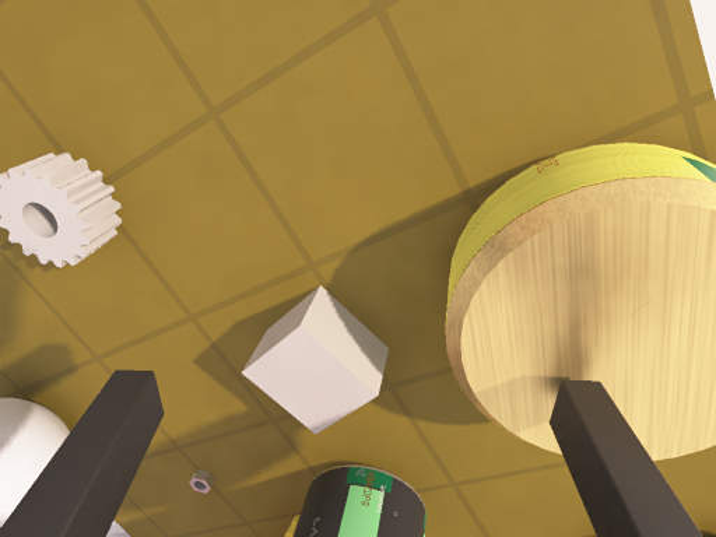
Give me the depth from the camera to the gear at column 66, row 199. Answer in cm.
approx. 15.2 cm
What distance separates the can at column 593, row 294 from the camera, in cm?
approx. 11.3 cm
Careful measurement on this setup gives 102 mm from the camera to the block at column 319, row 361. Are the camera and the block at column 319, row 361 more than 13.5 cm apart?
no
